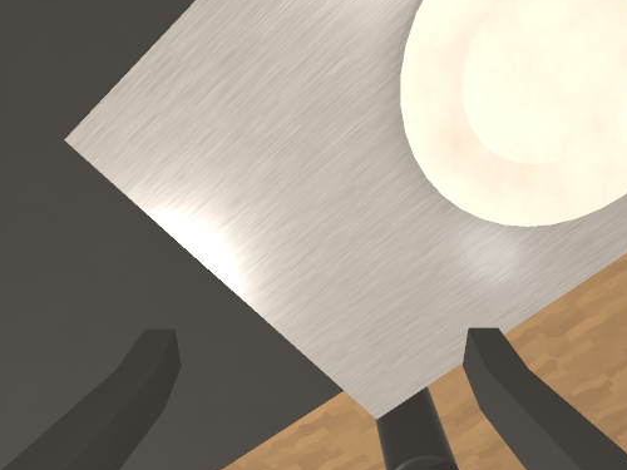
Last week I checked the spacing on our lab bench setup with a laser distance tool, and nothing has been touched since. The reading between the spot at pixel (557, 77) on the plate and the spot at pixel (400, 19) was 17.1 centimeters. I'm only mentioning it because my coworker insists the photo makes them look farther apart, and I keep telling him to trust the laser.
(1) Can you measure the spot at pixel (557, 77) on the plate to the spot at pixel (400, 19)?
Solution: 17.1 centimeters
